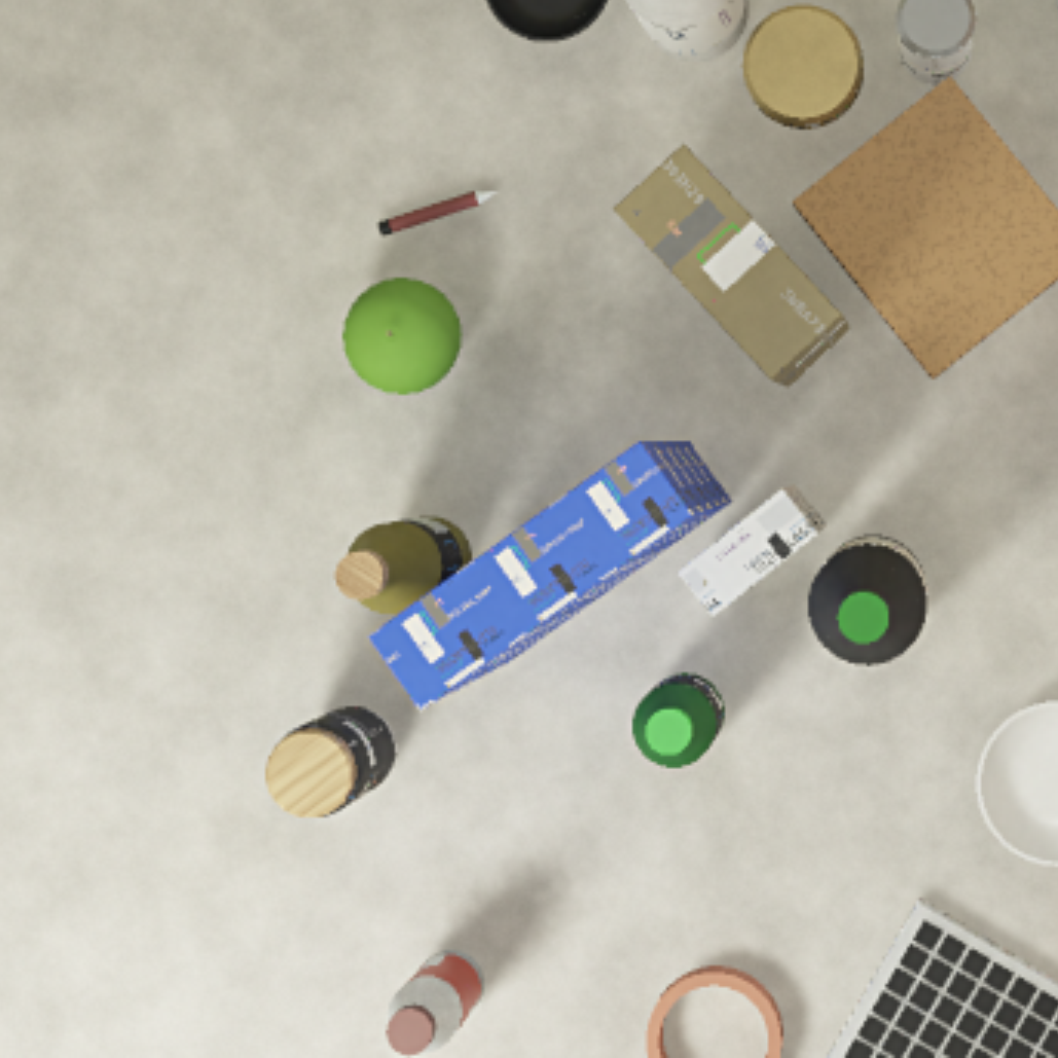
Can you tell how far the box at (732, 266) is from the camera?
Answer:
Seen from the camera, the box at (732, 266) lies at a depth of 1.61 m.
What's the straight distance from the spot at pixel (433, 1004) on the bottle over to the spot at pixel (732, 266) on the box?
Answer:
The 3D distance between the spot at pixel (433, 1004) on the bottle and the spot at pixel (732, 266) on the box comes to 0.53 m.
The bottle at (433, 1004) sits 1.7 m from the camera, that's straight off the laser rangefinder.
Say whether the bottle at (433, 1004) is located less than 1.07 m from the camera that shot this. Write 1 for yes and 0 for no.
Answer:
0
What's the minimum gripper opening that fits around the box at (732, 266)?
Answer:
The physical width of the box at (732, 266) comes out to 0.06 m.
